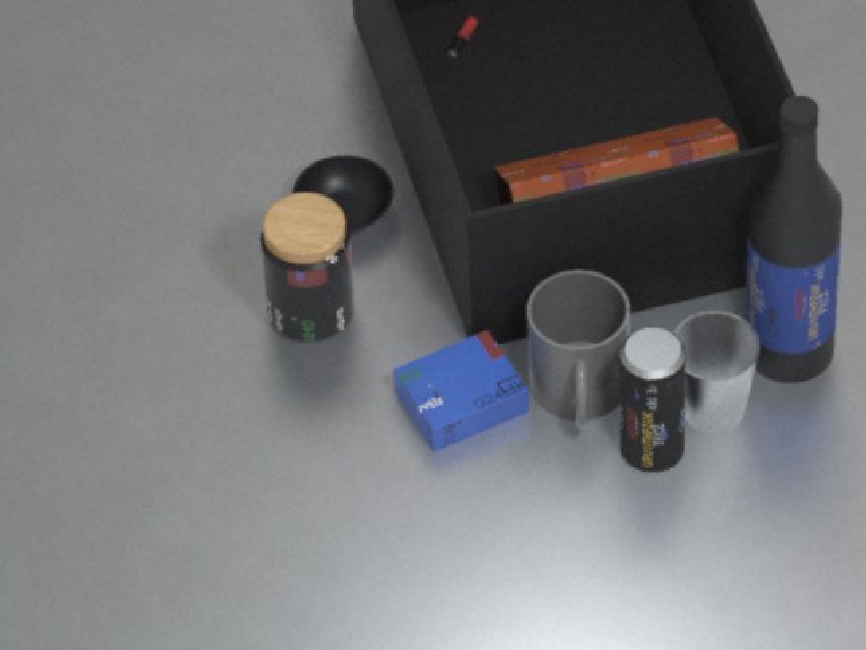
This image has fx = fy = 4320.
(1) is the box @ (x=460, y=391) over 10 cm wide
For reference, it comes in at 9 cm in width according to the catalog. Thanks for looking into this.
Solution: No.
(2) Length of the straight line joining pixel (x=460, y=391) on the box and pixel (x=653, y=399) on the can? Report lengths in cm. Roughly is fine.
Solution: I get 18 cm.
